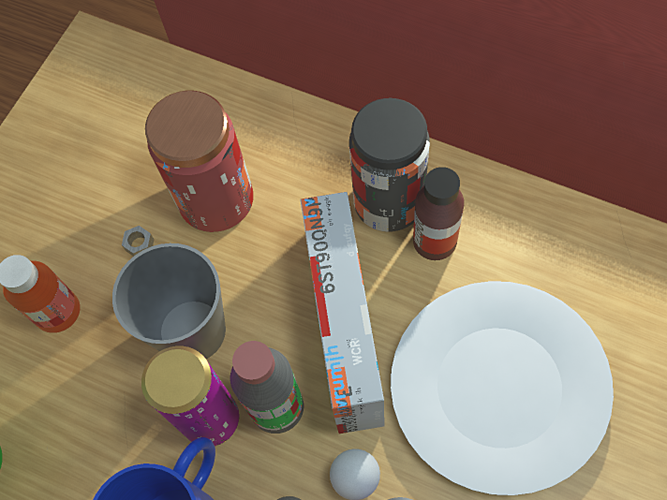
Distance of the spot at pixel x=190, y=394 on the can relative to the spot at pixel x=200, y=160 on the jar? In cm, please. approximately 20.3 centimeters
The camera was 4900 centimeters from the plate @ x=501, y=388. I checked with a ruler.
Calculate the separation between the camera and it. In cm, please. It looks closer to 72.8 centimeters, so I'd double-check that 4900 centimeters.
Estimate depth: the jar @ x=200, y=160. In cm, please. approximately 69.9 centimeters
